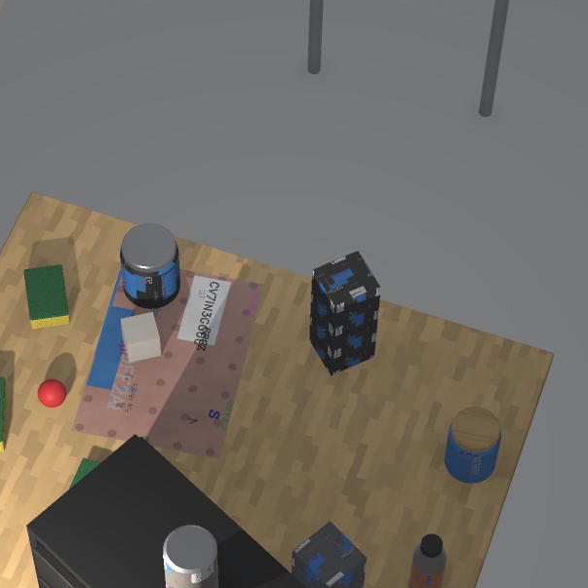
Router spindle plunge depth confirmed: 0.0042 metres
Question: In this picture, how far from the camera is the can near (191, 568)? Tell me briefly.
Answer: Around 2.55 metres.

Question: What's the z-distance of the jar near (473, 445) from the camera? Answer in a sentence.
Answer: The camera is 2.98 metres from the jar near (473, 445).

